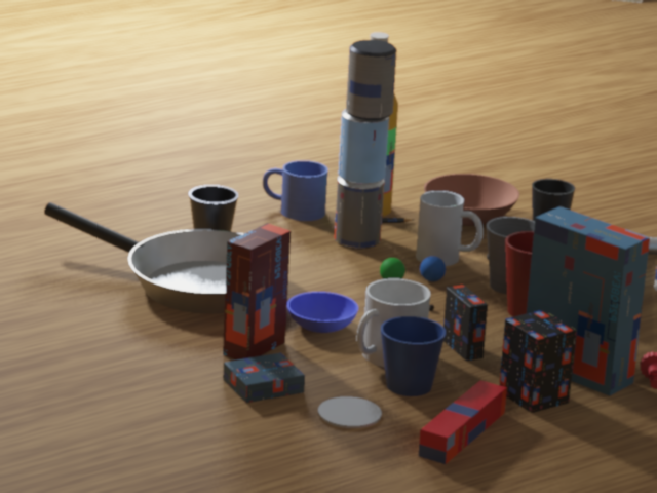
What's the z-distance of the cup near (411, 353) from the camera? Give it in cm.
about 330 cm
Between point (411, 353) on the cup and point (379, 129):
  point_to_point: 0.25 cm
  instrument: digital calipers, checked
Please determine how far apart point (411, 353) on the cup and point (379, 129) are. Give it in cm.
That 0.25 cm doesn't fit this picture. I'd estimate 54 cm.
